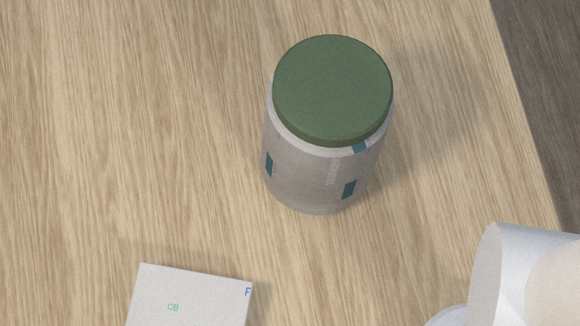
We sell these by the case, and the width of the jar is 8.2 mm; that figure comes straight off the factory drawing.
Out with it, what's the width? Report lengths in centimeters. About 8.2 cm, going by the photo. Is 8.2 mm a typo?
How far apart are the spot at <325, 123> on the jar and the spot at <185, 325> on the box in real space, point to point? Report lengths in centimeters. That's roughly 17.1 cm.
